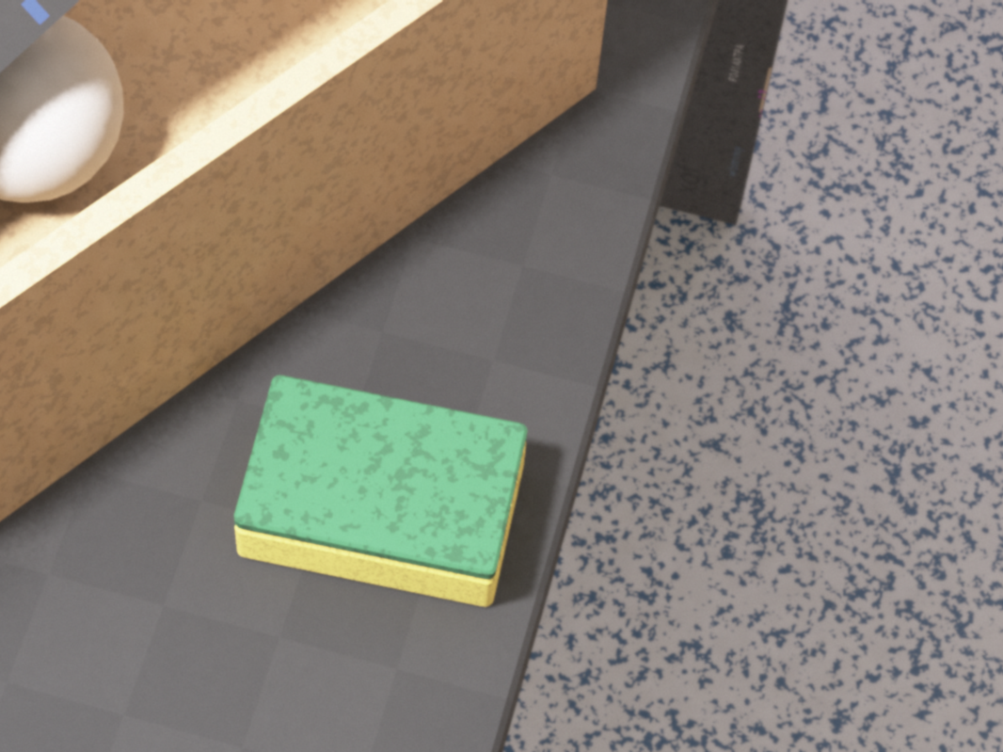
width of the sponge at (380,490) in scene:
61 mm
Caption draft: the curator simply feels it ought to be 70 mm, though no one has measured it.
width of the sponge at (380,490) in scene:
61 mm
